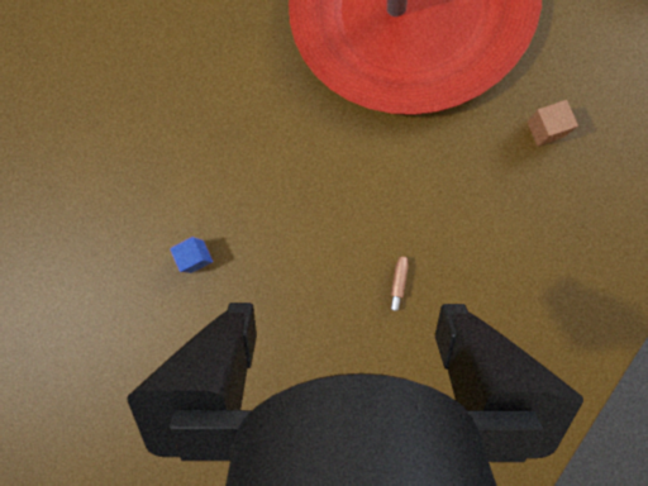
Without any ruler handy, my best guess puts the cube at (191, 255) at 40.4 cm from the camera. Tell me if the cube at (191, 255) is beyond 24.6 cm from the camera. Yes.
